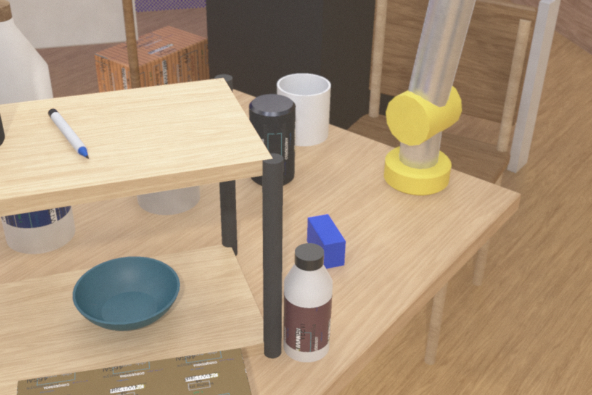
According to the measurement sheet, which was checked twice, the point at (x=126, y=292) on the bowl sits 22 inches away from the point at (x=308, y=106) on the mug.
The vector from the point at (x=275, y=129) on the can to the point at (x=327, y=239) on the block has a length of 9.8 inches.
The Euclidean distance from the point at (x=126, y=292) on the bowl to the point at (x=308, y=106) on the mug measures 22 inches.
